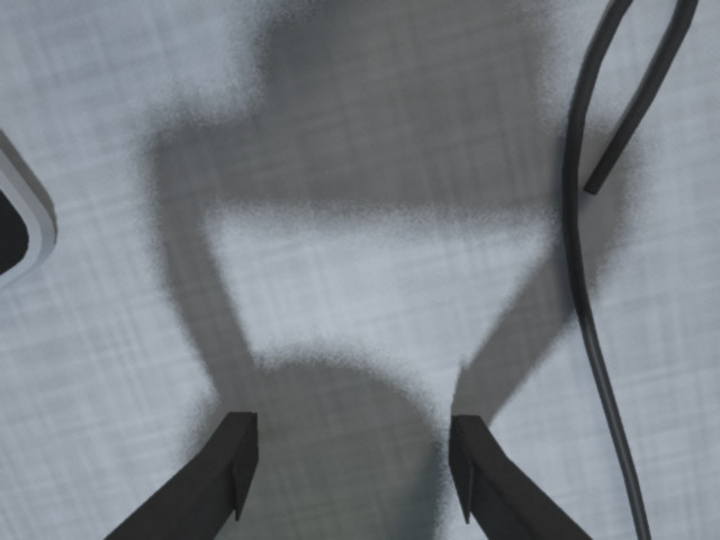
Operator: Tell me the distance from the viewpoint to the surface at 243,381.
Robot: 5.2 inches
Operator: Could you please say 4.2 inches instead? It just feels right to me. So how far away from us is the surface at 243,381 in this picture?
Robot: 5.2 inches
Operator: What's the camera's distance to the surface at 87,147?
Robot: 4.7 inches
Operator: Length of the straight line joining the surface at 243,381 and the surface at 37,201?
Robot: 2.7 inches
